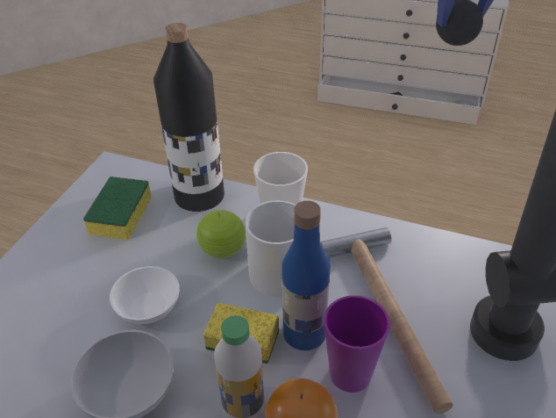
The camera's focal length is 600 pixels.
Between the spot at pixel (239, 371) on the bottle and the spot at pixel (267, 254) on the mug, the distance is 20.3cm.
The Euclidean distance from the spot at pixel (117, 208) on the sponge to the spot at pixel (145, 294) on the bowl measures 16.9cm.
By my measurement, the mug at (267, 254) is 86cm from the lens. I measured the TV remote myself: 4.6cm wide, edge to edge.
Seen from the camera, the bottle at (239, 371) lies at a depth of 68.7cm.
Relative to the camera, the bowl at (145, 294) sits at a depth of 92.2cm.
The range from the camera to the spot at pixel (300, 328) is 81.4cm.
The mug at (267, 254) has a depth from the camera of 86cm.
